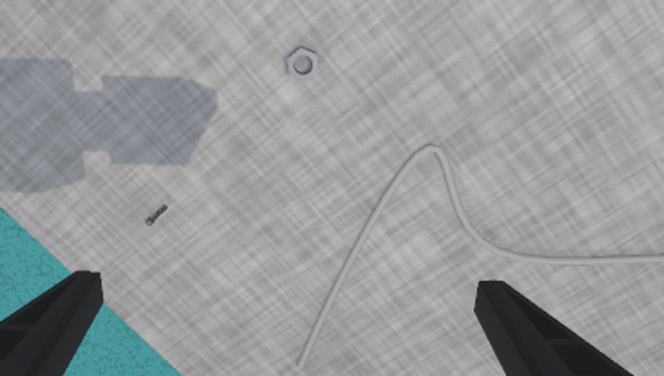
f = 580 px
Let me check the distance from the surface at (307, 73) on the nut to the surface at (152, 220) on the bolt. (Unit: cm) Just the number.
15.8
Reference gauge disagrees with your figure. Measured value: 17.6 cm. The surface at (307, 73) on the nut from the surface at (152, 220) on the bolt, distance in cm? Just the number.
17.6
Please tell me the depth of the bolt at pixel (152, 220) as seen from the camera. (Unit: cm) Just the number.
47.1
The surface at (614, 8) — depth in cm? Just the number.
42.9
